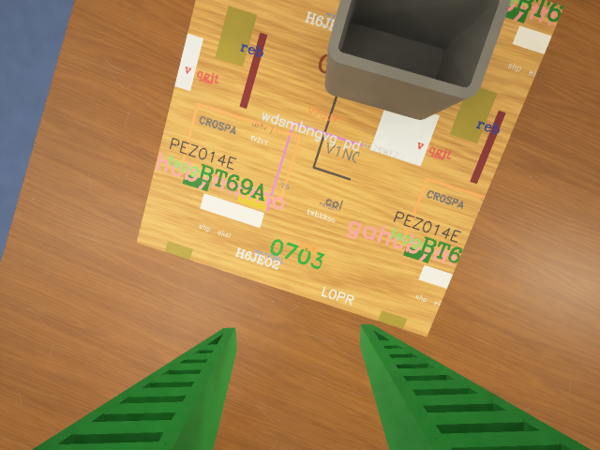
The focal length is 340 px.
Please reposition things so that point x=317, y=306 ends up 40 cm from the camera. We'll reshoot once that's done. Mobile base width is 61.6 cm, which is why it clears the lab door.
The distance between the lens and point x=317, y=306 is 31.3 cm.
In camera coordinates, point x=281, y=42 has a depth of 27.8 cm.
